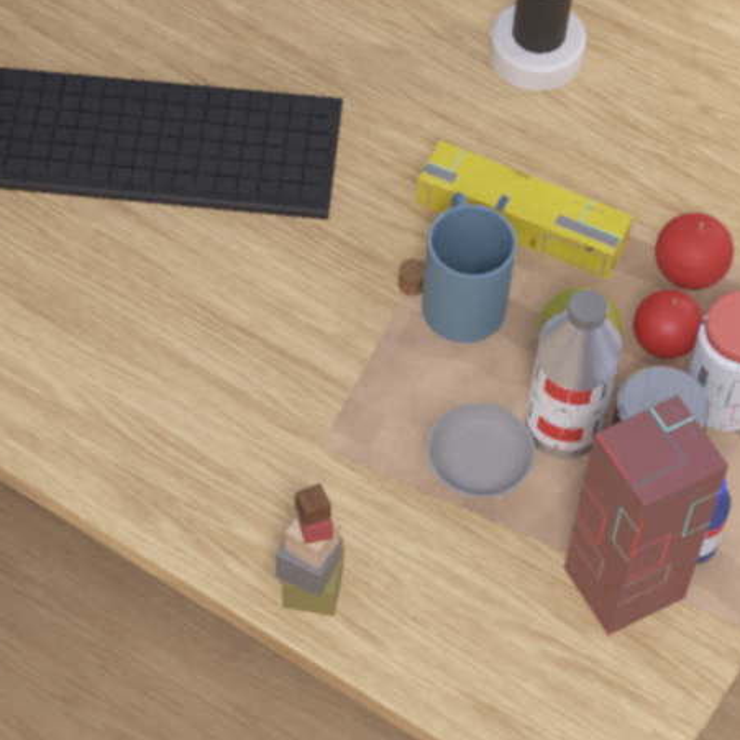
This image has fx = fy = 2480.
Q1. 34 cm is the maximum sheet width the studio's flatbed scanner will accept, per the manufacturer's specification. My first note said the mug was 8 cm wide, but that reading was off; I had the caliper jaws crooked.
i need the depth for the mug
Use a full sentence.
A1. The z-distance from the camera to the mug is 214 cm.

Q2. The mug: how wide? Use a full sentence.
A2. Measured across, the mug comes to 7 cm.

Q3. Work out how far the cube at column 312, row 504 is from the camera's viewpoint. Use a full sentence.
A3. The range from the camera to the cube at column 312, row 504 is 188 cm.

